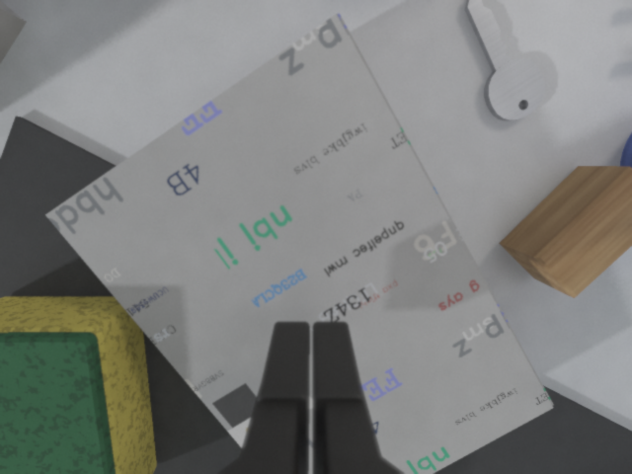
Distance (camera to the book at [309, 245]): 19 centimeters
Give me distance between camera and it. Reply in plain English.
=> The distance from the camera to the book at [309, 245] is 19 centimeters.
